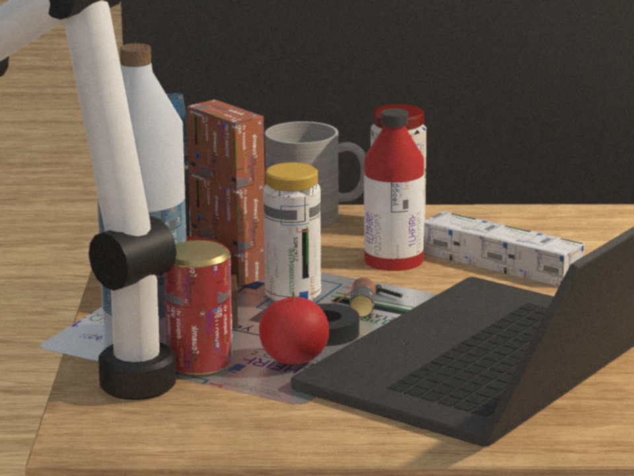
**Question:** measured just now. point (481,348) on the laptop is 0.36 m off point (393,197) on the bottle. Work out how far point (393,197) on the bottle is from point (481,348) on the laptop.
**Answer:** 0.36 m

